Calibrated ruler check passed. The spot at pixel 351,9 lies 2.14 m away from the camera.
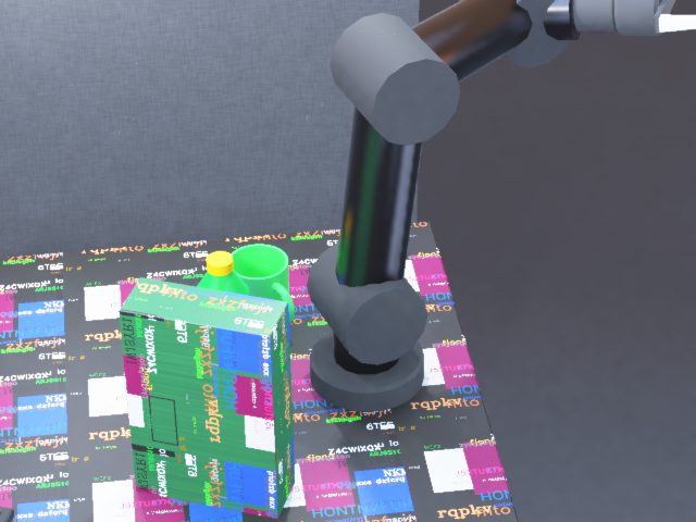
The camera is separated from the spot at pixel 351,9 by 2.14 m.
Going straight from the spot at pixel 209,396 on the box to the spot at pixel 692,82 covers 2.03 m.
